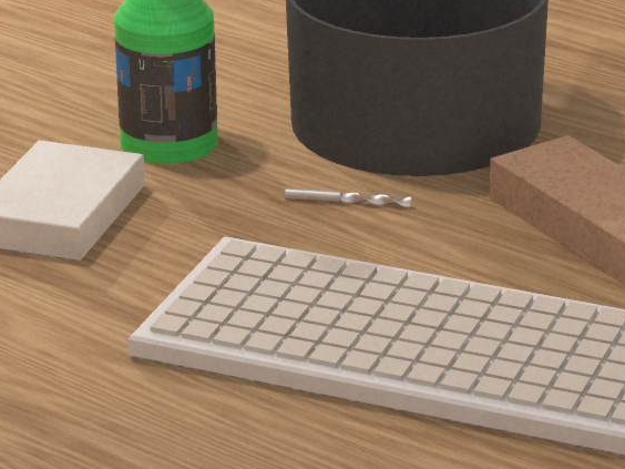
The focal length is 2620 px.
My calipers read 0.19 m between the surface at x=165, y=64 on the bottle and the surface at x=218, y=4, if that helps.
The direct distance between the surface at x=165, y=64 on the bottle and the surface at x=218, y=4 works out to 0.19 m.
